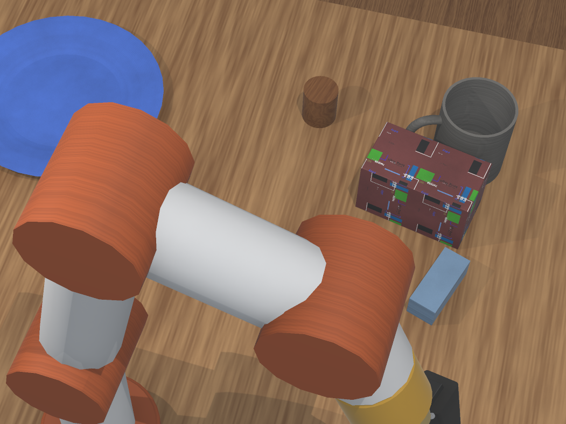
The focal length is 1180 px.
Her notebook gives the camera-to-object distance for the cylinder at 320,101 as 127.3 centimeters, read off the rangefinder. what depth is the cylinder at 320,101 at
Measured from the camera, the cylinder at 320,101 is 127.3 centimeters away.
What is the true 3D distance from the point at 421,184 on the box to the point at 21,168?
A straight line from the point at 421,184 on the box to the point at 21,168 would be 42.4 centimeters long.
